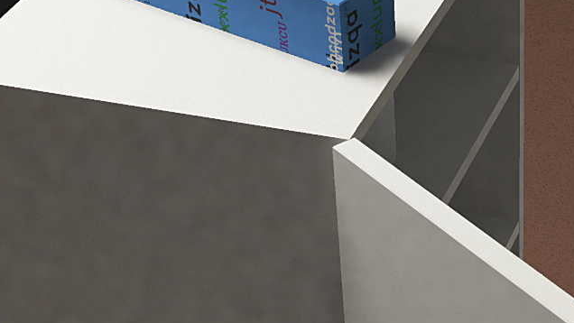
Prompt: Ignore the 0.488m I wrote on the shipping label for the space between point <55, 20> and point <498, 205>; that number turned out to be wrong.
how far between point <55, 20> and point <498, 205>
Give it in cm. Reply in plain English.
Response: Point <55, 20> and point <498, 205> are 39.6 centimeters apart.

